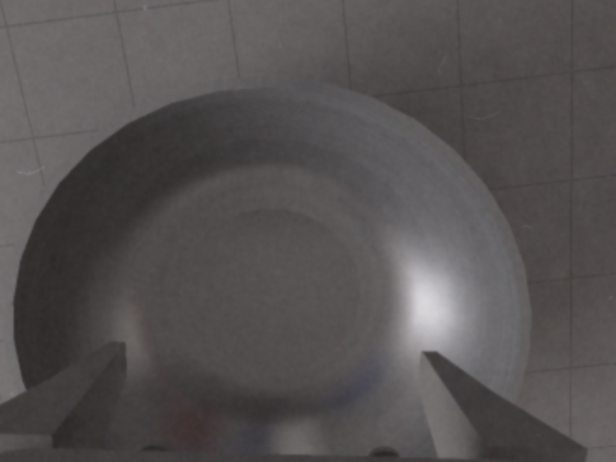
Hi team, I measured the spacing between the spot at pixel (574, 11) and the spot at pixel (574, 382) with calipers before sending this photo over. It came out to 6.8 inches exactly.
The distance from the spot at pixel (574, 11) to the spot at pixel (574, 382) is 6.8 inches.
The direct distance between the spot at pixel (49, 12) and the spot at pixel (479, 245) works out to 7.8 inches.
